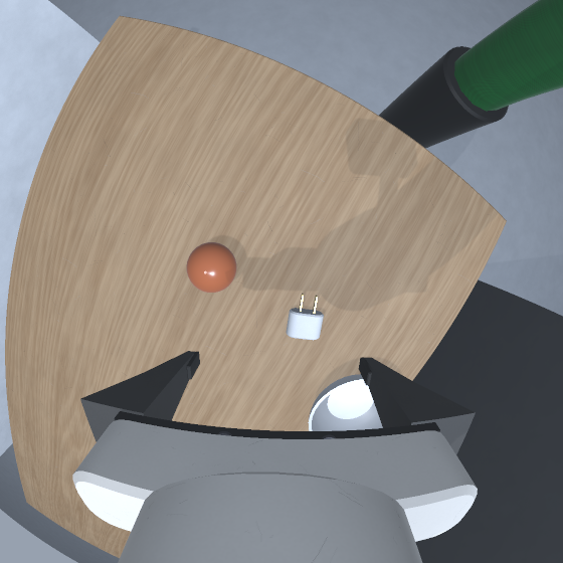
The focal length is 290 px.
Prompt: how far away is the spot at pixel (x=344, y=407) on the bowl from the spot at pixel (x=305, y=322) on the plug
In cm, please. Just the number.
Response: 11.9

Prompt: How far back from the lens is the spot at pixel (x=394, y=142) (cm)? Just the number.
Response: 23.5

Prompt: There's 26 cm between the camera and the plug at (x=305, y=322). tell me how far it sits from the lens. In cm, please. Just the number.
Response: 26

